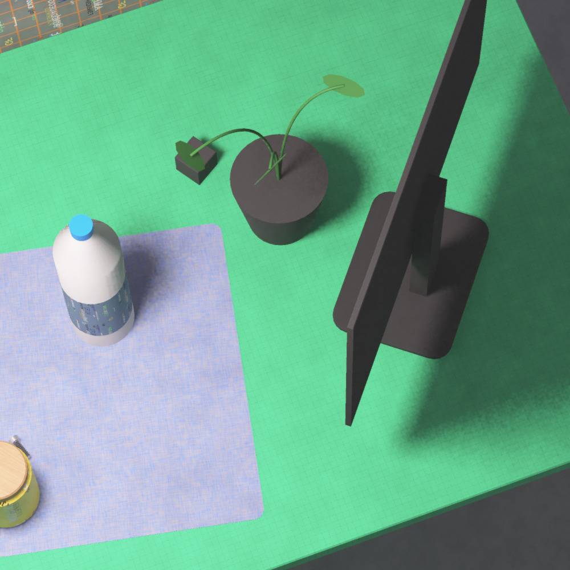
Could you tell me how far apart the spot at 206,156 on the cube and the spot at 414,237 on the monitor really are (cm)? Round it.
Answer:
37
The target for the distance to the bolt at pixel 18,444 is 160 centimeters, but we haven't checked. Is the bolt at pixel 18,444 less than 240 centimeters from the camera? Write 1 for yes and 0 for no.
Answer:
0
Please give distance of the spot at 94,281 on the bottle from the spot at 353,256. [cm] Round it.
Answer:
42
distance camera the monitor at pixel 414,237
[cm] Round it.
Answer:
310
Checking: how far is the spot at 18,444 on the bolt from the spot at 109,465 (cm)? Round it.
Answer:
13
